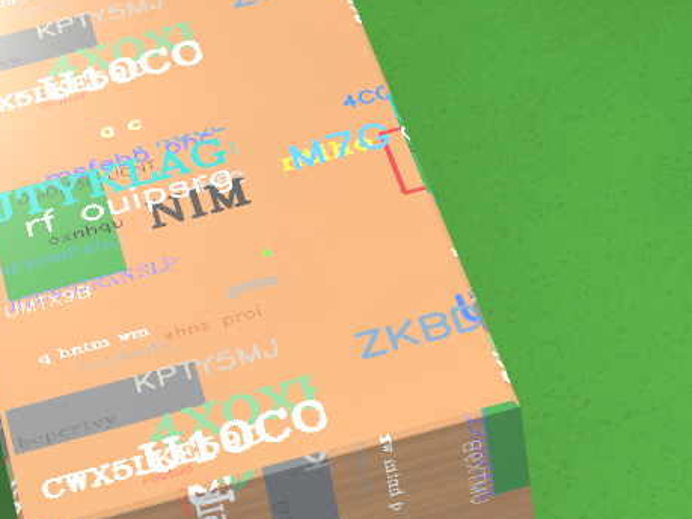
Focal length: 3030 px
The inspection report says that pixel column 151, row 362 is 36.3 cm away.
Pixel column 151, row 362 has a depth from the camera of 36.3 cm.
